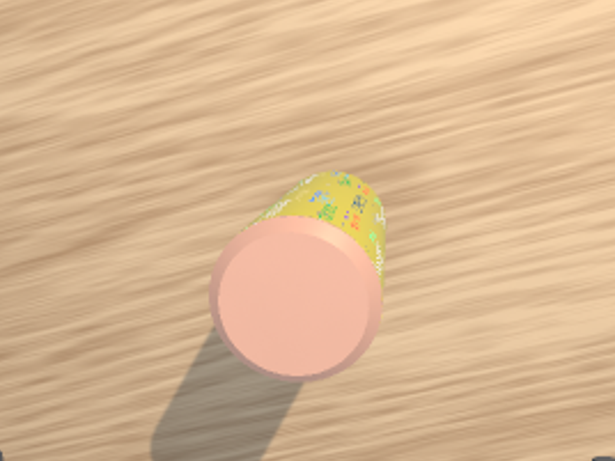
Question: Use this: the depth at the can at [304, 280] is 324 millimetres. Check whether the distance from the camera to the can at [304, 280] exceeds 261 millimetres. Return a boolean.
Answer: True

